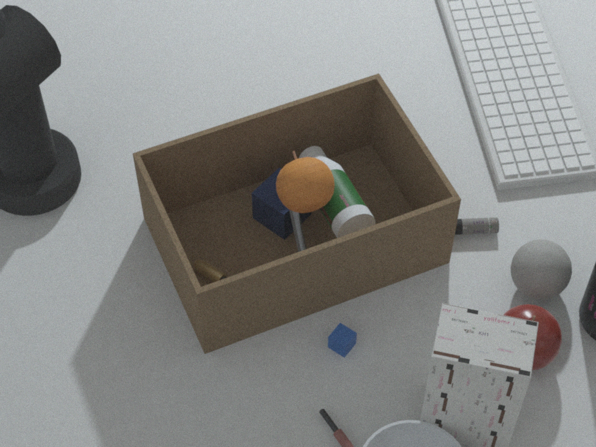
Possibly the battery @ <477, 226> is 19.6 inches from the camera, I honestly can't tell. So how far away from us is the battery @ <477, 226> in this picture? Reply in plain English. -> The depth of the battery @ <477, 226> is 53.8 inches.
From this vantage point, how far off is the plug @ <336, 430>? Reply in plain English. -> The camera sees the plug @ <336, 430> at a depth of 48.1 inches.
